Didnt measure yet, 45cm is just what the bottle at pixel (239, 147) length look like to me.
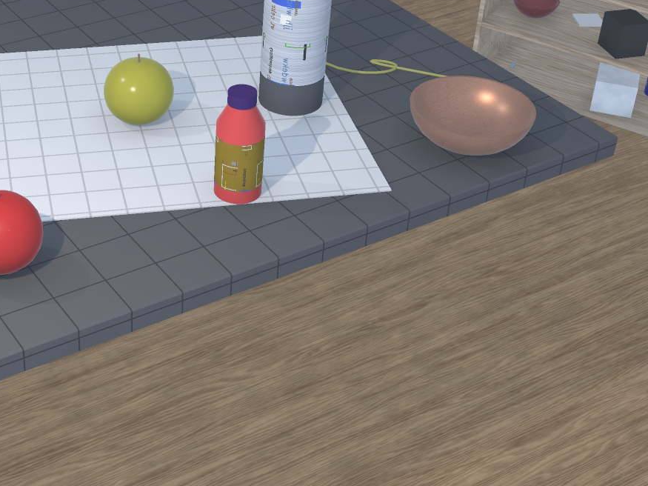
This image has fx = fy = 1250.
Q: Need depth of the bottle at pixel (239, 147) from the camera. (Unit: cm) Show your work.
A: Actual size ≈ 12.8 cm
Edges: (236, 203), (243, 84)
Size in pixels = sqrt((243 - 236)^2 + (203 - 84)^2) = 119 px
Distance = focal length * actual size / size in pixels = 1250 * 12.8 / 119 = 134.5 cm
